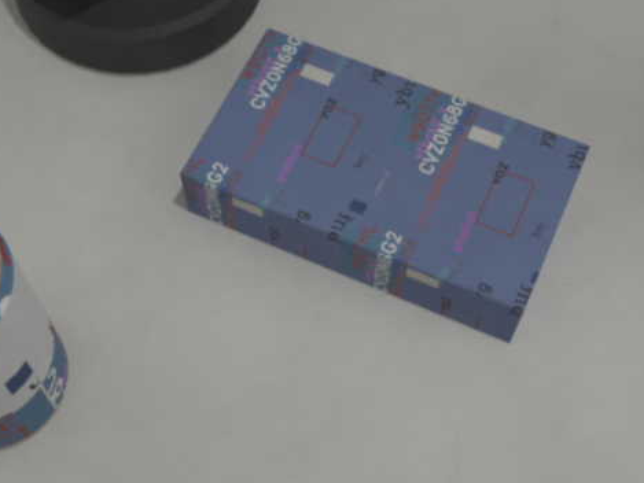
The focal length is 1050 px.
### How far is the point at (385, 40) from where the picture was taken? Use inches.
~22.1 in.

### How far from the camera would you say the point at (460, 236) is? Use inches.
~18.3 in.

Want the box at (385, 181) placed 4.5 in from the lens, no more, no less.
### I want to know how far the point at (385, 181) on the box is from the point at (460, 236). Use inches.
~1.7 in.

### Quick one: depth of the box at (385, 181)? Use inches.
~18.8 in.

